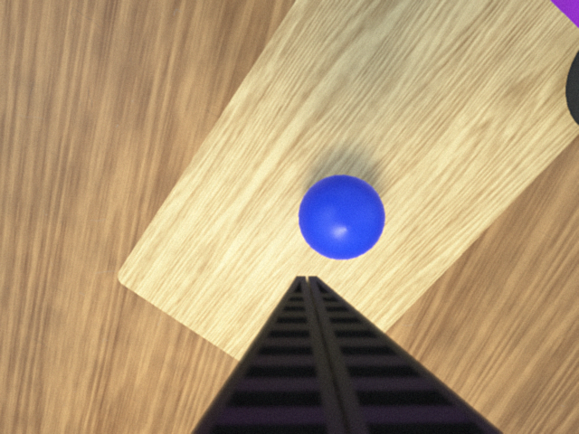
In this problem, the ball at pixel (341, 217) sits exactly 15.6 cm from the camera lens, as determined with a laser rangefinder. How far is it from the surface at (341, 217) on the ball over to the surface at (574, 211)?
21.9 cm
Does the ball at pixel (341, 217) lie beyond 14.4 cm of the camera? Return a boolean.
True
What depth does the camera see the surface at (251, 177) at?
21.5 cm
